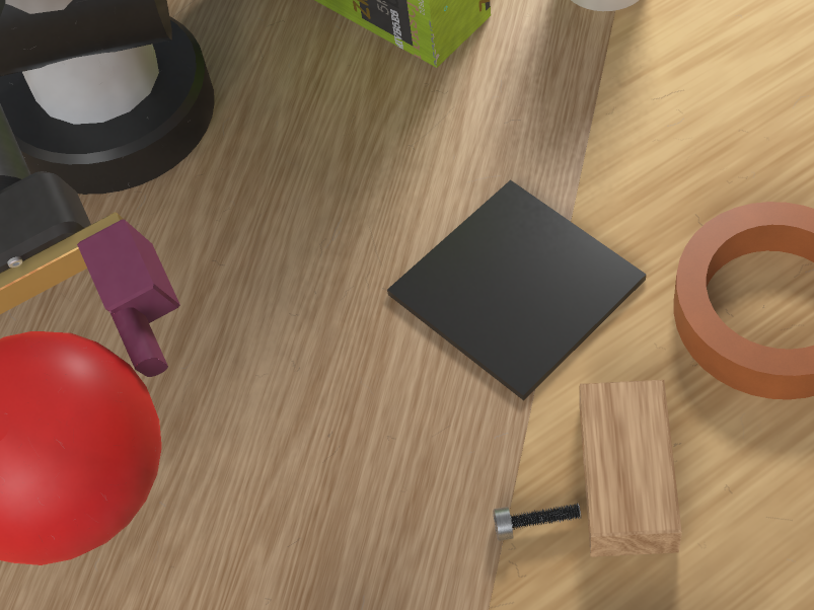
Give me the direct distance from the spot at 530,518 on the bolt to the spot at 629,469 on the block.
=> A straight line from the spot at 530,518 on the bolt to the spot at 629,469 on the block would be 5.2 centimeters long.
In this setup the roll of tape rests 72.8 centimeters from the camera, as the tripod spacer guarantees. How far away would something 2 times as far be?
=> Going by the figure you gave, it's 145.6 centimeters.
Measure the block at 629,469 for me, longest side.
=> The longest visible dimension of the block at 629,469 is 8.2 centimeters.
